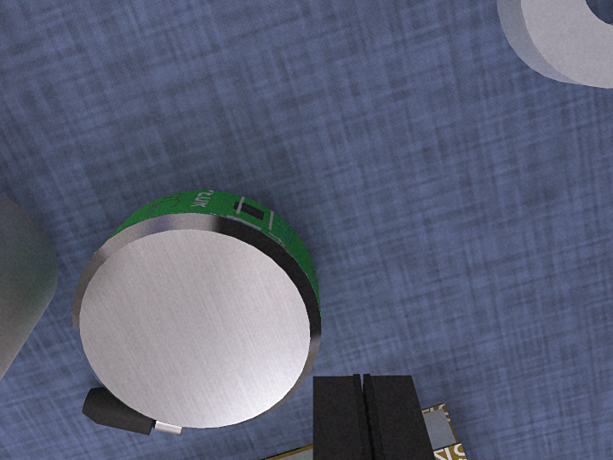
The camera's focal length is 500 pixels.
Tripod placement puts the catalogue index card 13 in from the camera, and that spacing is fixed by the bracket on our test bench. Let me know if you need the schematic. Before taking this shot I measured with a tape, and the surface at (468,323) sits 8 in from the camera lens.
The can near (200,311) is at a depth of 6 in.
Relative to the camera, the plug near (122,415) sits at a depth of 8 in.
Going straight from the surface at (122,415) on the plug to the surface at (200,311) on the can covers 3 in.
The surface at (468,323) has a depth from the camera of 8 in.
